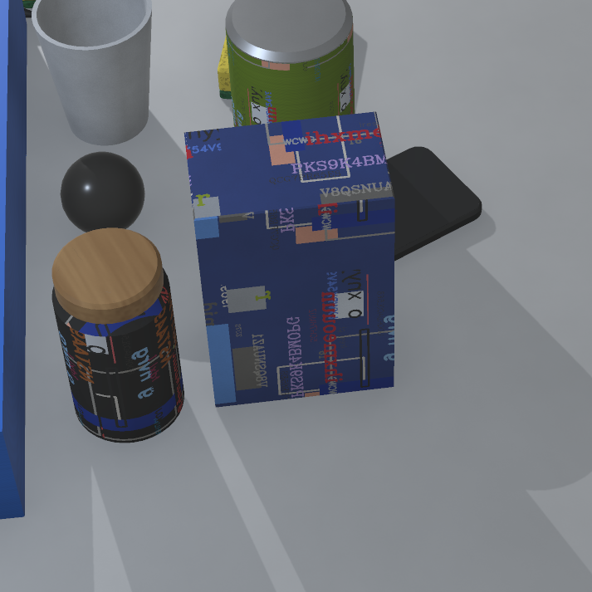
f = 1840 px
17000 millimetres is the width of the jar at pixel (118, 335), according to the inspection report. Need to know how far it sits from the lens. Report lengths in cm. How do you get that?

17000 millimetres can't be right, so I'll go by the picture.
Real span ≈ 5.9 cm
Edge pixels: (62, 346), (174, 324)
Span in pixels = √((174 - 62)² + (346 - 324)²) = 114 px
Distance from the camera = focal length × real span / span in pixels = 1840 × 5.9 / 114 = 95.2 cm
